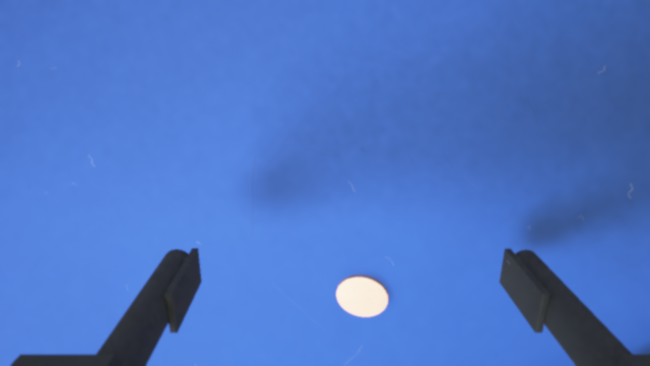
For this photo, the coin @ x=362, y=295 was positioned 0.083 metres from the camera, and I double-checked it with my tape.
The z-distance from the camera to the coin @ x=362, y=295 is 0.083 metres.
